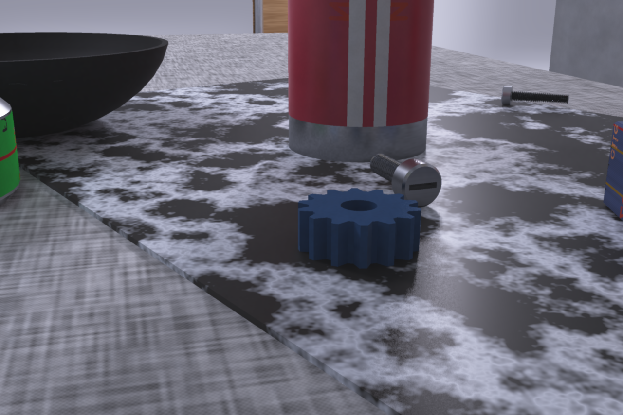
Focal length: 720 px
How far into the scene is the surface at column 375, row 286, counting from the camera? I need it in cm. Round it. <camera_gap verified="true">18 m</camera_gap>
That 18 m doesn't fit this picture. I'd estimate 18 centimetres.
